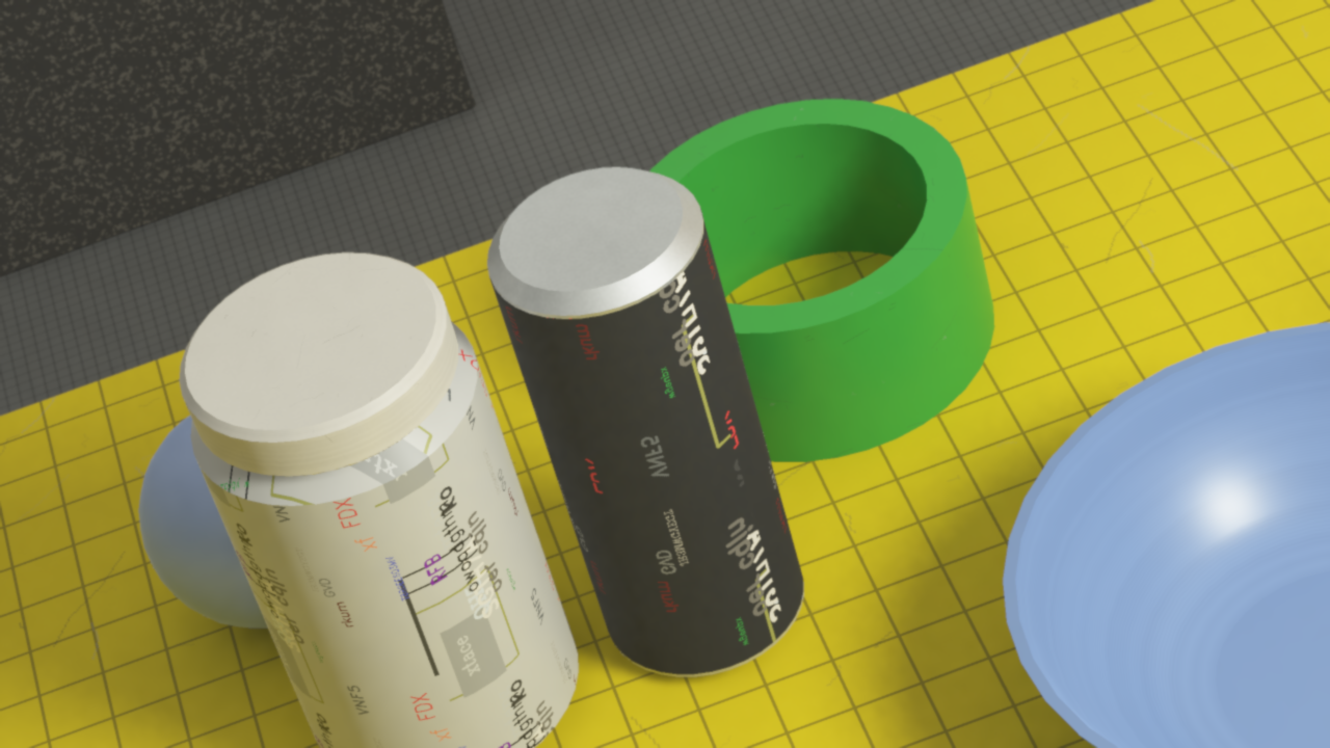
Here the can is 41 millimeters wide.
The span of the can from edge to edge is 41 millimeters.
